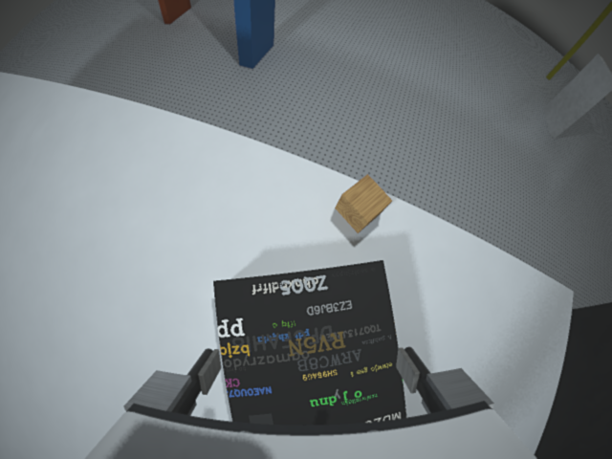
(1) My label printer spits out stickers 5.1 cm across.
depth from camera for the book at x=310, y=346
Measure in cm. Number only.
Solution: 23.4
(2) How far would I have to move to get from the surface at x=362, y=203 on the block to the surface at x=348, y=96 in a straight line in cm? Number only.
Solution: 134
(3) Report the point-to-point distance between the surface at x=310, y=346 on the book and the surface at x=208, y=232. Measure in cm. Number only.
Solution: 15.6
